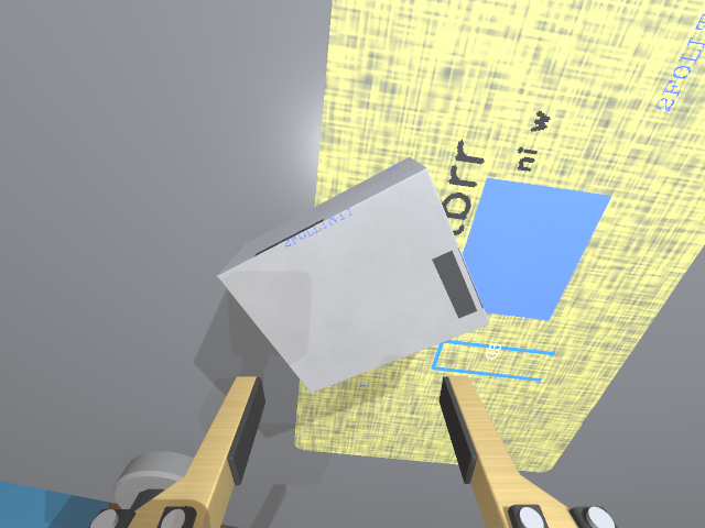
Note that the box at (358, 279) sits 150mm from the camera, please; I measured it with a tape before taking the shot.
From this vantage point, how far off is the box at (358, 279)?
150mm

